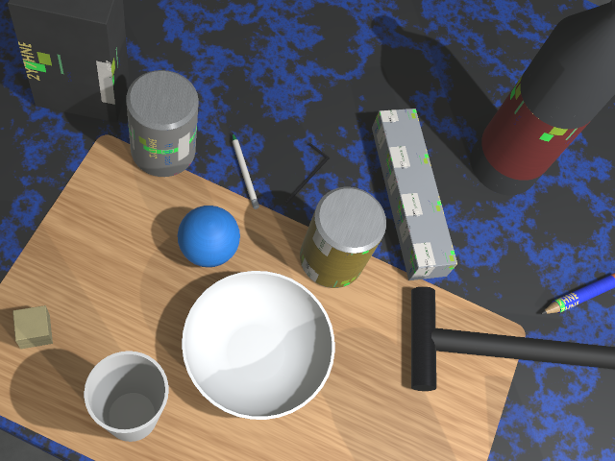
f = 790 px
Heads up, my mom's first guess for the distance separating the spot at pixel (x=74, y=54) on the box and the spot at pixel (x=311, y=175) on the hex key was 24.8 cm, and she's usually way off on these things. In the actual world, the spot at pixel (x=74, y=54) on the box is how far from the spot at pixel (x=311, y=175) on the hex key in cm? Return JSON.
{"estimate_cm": 29.7}
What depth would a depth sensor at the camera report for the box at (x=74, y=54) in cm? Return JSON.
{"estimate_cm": 81.3}
